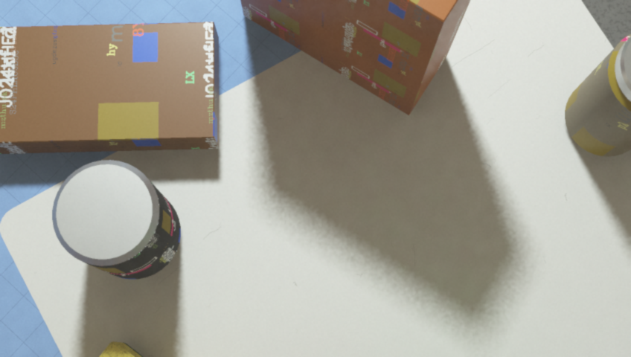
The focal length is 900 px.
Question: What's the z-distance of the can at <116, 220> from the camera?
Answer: 61.7 cm

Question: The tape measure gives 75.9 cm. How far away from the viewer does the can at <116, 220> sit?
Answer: 75.9 cm

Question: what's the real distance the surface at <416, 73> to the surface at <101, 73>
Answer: 30.9 cm

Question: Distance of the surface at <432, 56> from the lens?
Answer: 75.2 cm

